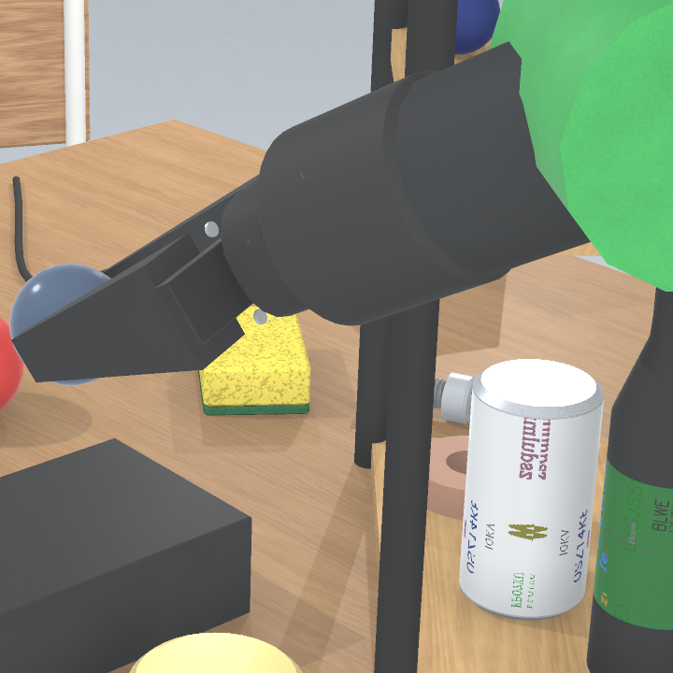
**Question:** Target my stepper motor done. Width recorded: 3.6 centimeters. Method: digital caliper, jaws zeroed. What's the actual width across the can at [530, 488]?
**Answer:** 6.5 centimeters

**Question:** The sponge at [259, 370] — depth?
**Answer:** 129.1 centimeters

